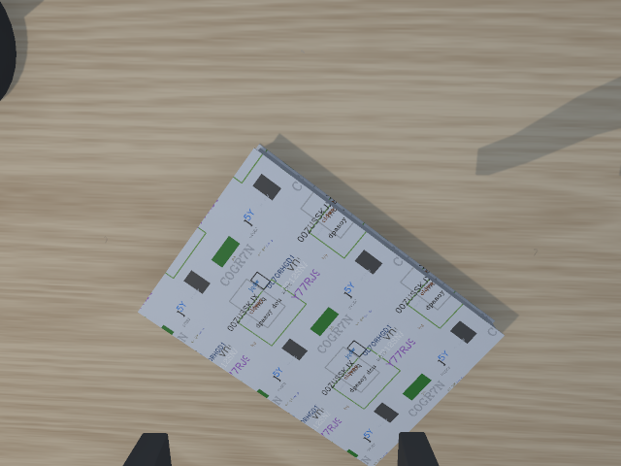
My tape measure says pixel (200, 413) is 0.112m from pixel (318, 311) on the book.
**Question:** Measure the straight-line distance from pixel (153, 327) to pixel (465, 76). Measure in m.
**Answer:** roughly 0.224m

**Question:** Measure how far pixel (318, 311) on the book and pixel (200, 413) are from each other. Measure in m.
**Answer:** 0.112m

